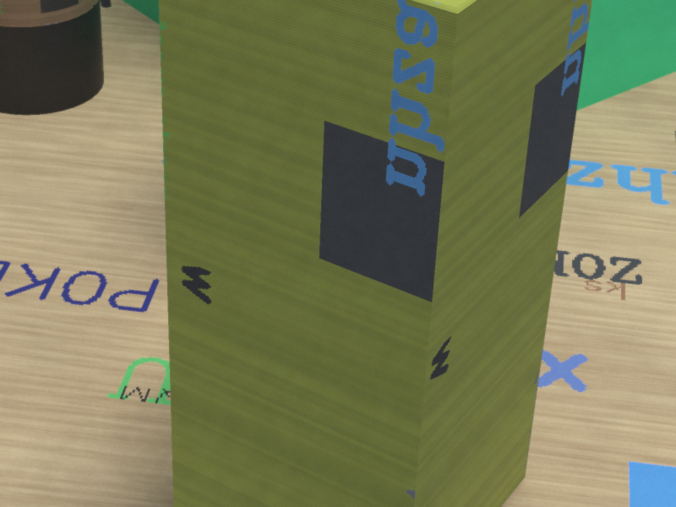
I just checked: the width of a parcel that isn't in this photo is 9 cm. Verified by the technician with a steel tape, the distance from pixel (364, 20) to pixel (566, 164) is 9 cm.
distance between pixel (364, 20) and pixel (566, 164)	9 cm
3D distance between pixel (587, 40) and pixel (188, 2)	30 cm
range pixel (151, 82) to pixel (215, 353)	27 cm
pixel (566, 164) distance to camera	38 cm
